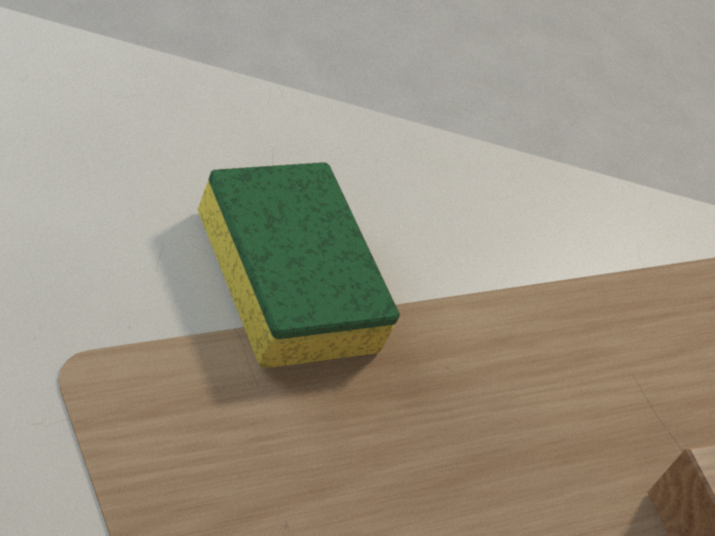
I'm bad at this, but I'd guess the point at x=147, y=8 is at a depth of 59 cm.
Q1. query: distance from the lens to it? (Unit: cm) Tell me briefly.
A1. The z-distance from the camera to the point at x=147, y=8 is 178 cm.

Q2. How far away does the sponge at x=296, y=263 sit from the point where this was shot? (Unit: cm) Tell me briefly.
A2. The z-distance from the camera to the sponge at x=296, y=263 is 60 cm.

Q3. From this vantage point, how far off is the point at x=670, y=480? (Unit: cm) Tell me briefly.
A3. Along the camera's viewing axis, the point at x=670, y=480 is 60 cm out.

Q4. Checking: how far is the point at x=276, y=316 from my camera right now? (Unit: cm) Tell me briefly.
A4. The z-distance from the camera to the point at x=276, y=316 is 58 cm.

